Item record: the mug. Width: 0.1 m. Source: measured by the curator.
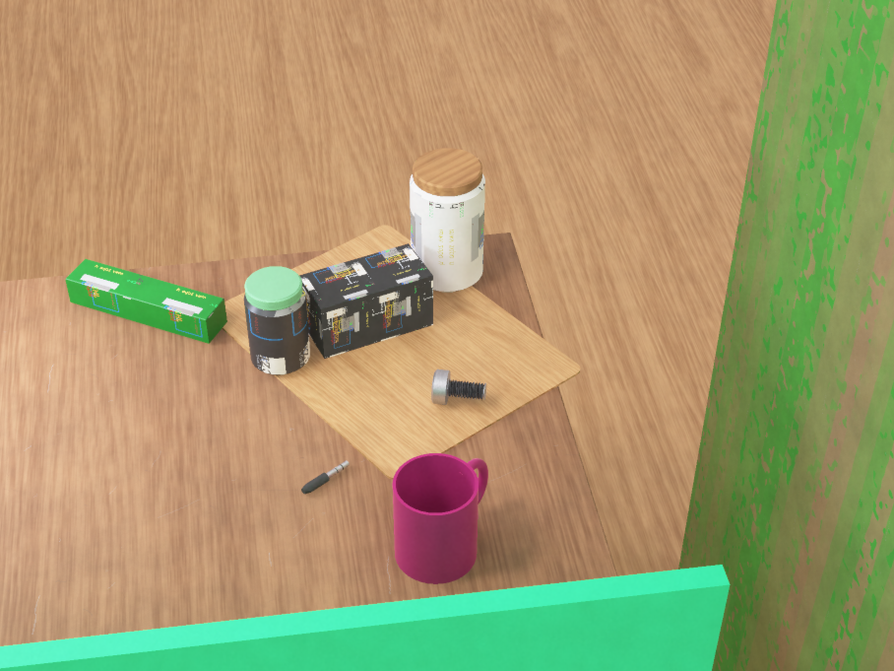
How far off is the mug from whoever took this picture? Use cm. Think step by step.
True size = 10.0 cm (your figure)
Edges: (394, 513), (476, 524)
Size in the image = sqrt((476 - 394)^2 + (524 - 513)^2) = 83 px
Focal length: about 1470 px
Distance from the camera = focal length * true size / size in the image = 1470 * 10.0 / 83 = 177.1 cm
